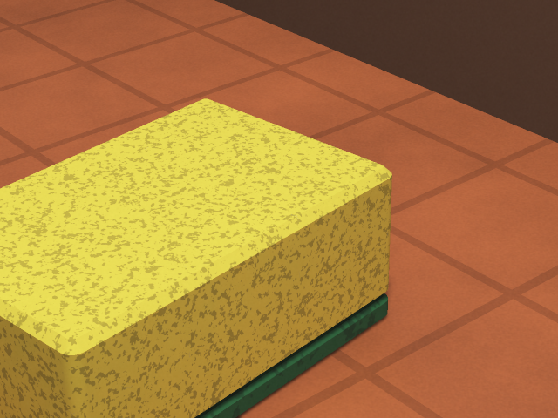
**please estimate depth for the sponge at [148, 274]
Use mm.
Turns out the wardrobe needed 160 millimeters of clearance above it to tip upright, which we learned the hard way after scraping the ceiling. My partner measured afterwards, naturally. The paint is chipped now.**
246 millimetres

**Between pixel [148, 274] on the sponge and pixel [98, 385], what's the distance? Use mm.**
25 millimetres

